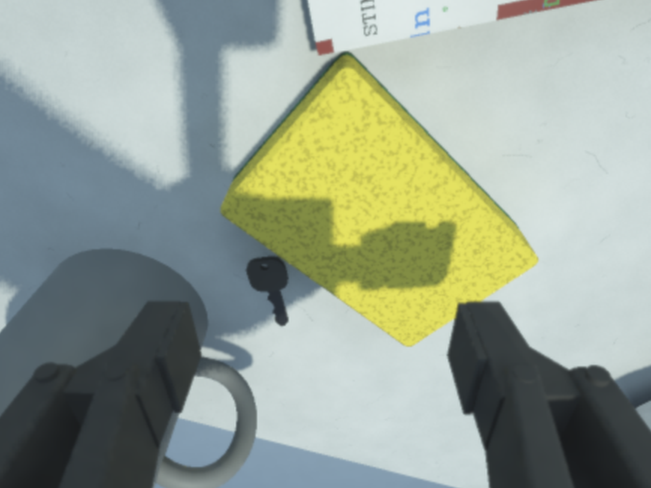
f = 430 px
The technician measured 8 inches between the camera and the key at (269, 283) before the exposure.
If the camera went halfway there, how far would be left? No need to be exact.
4 inches
